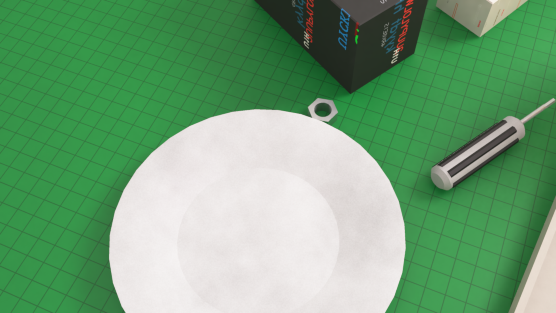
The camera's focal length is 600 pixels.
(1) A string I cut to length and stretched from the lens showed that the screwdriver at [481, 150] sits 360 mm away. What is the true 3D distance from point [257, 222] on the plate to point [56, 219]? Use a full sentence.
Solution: A string stretched from point [257, 222] on the plate to point [56, 219] would measure 122 mm.
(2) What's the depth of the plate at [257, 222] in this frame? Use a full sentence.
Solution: The depth of the plate at [257, 222] is 354 mm.
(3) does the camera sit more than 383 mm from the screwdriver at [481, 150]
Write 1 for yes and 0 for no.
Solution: 0
